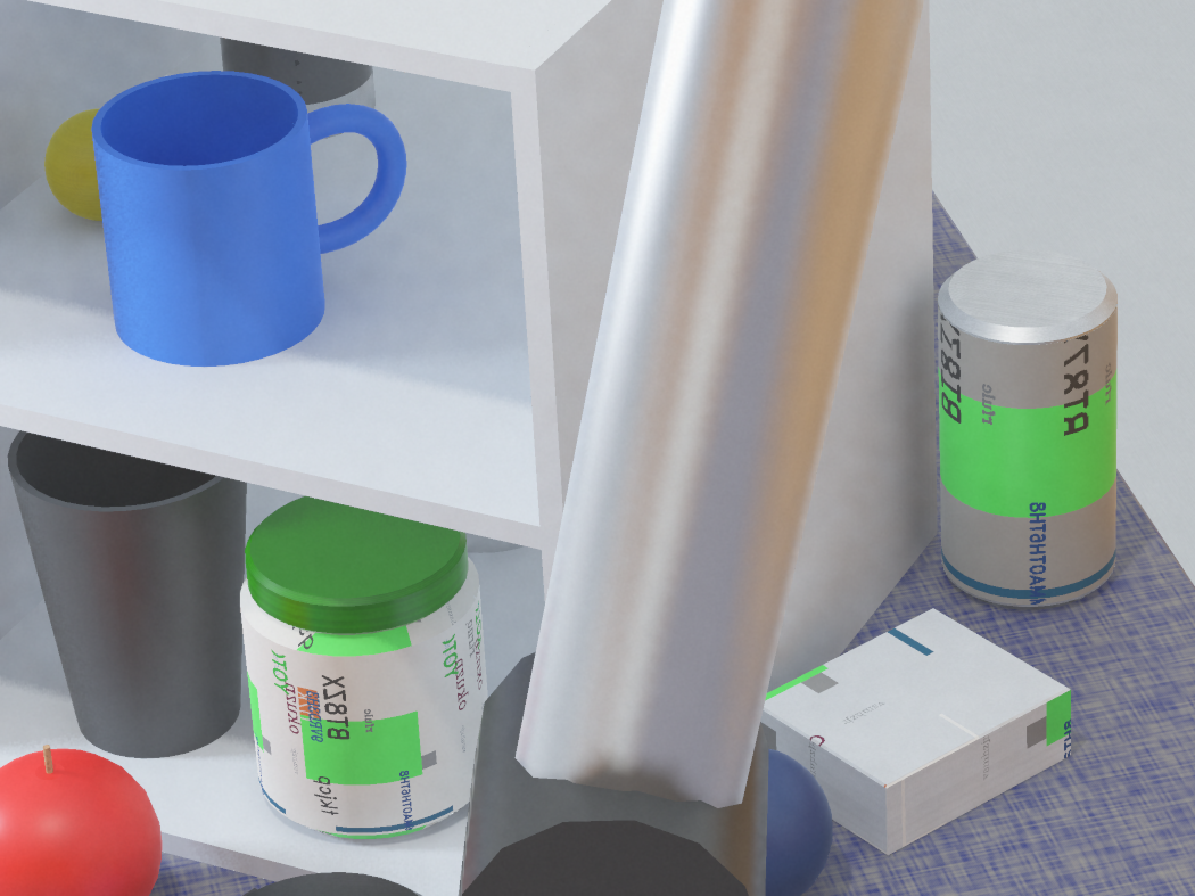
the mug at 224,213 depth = 5.2 feet
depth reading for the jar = 5.3 feet
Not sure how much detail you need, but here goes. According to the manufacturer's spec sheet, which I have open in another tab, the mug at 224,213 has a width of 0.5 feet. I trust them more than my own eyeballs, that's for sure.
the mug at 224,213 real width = 0.5 feet
